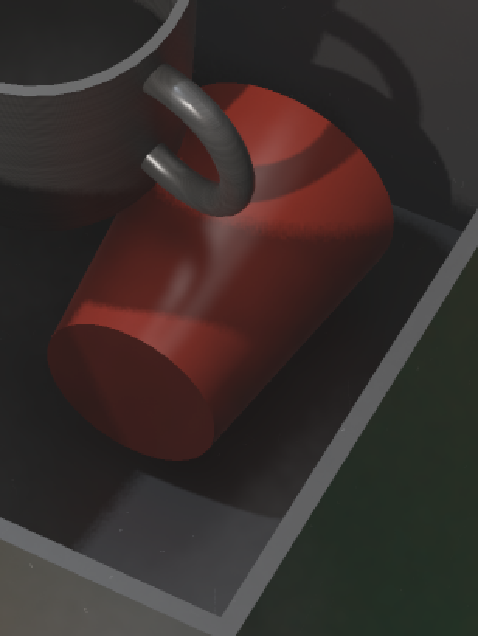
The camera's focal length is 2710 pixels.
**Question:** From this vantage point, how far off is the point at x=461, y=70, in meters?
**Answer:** 0.844 metres

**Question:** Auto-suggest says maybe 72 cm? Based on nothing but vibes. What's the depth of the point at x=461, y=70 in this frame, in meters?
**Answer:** 0.844 metres

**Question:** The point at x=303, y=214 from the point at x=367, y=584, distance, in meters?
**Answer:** 0.2 metres

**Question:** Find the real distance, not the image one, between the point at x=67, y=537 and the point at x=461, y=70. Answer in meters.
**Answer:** 0.189 metres

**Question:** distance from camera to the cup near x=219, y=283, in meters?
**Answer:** 0.797 metres

